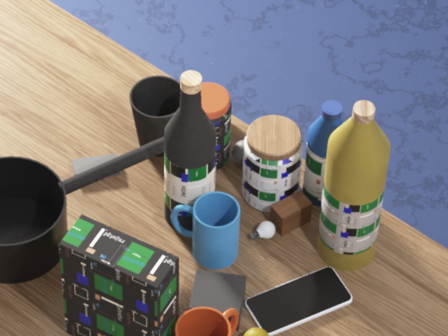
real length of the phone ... 0.15 m
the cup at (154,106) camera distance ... 2.67 m
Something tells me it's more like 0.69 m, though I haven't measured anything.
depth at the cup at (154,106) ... 2.67 m
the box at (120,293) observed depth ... 2.3 m
